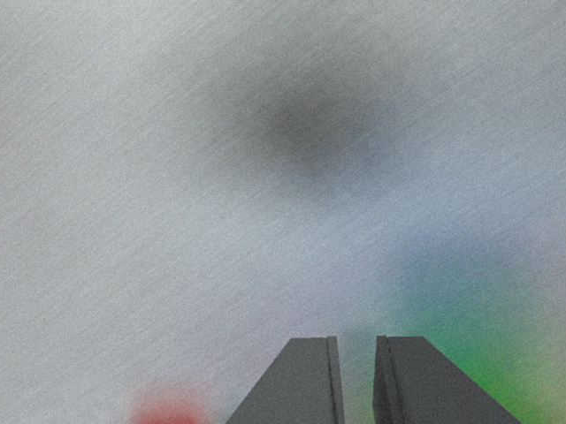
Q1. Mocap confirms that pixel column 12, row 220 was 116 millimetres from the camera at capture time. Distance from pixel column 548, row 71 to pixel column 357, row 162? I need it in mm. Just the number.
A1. 38

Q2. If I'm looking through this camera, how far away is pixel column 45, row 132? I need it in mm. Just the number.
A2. 108

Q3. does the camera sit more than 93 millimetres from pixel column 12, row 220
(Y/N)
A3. Y

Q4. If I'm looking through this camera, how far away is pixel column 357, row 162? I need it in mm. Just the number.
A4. 112

